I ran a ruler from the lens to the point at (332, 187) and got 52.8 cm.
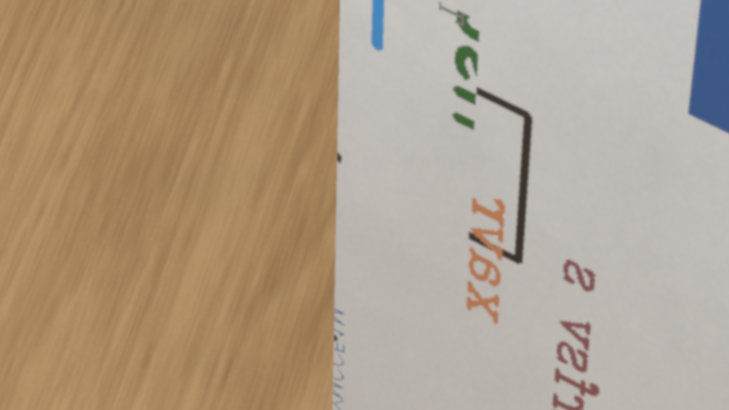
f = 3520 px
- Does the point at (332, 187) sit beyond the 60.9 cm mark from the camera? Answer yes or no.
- No.
